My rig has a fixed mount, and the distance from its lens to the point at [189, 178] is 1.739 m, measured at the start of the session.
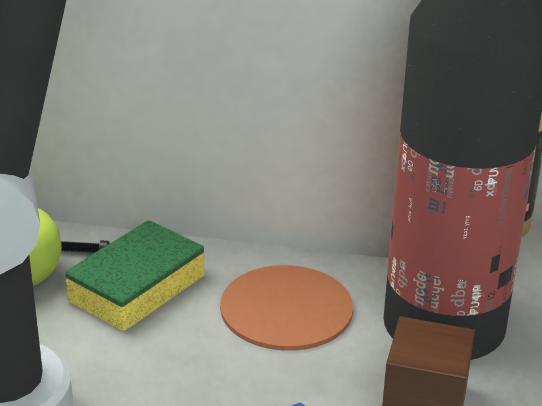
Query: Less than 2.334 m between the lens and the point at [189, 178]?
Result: yes
